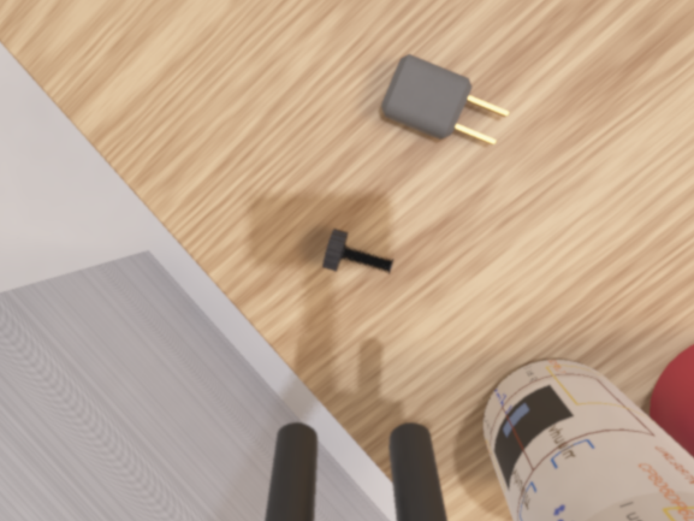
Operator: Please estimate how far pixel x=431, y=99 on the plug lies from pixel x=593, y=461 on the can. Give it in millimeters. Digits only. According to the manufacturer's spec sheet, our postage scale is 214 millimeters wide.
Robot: 145
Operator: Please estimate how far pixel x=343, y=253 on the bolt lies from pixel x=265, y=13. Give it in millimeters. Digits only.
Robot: 115
